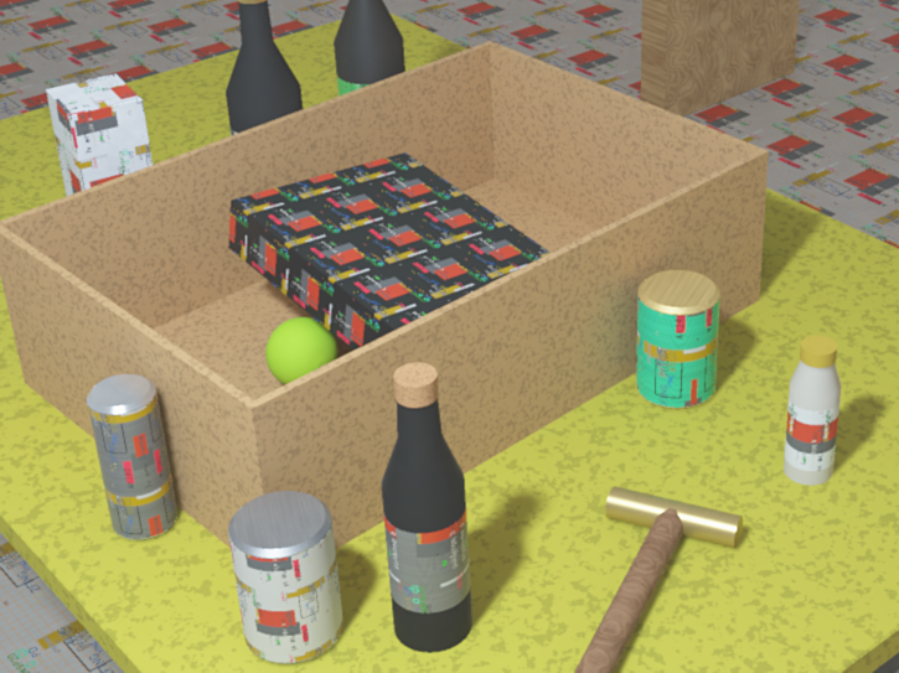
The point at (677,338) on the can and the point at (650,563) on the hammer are 0.8 ft apart.
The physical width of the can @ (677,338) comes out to 0.2 ft.
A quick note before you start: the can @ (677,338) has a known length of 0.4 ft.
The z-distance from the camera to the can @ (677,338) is 4.5 ft.
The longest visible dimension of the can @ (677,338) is 0.4 ft.
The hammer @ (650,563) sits 3.9 ft from the camera.
